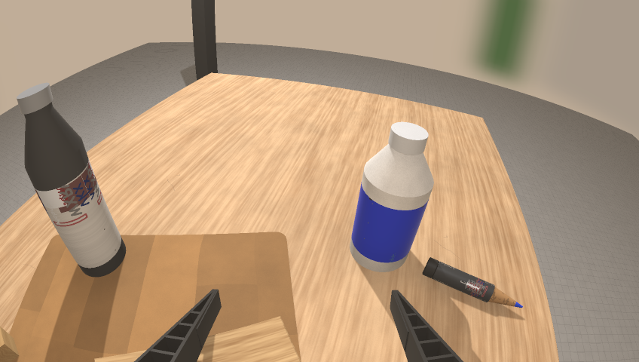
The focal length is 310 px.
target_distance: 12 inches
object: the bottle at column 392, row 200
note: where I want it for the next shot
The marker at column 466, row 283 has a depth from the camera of 10.2 inches.
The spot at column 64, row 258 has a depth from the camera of 10.1 inches.
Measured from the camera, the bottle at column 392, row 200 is 9.3 inches away.
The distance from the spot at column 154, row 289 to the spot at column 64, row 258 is 5.1 inches.
